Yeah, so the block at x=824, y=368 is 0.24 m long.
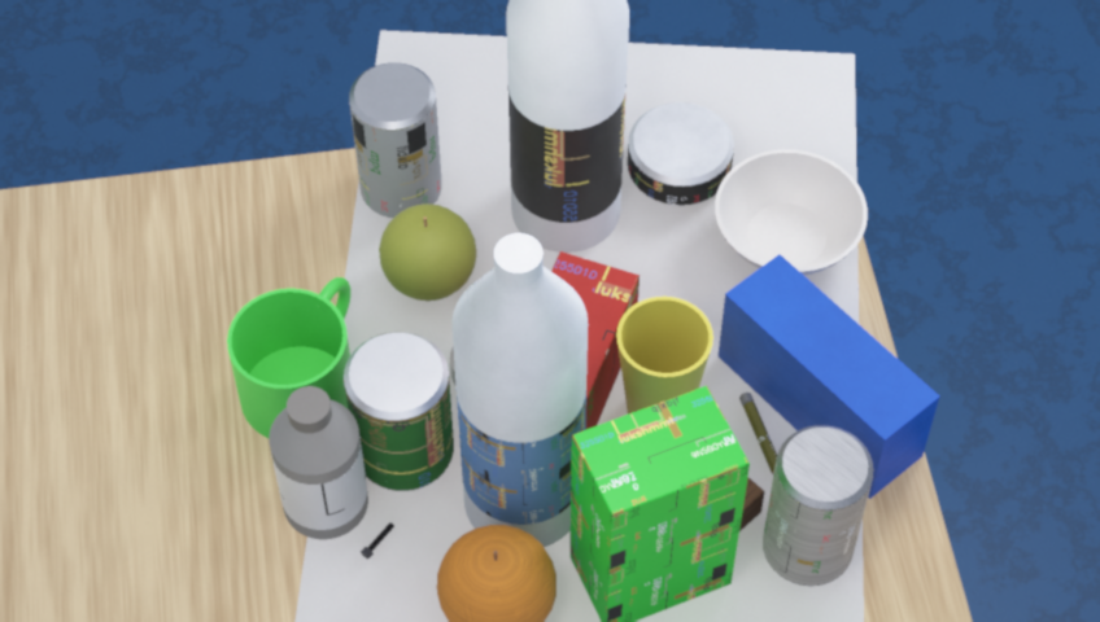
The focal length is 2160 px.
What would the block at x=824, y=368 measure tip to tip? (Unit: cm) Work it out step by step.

Actual size: about 24.0 cm (from the question)
There's nothing to calculate: the length is 24.0 cm.
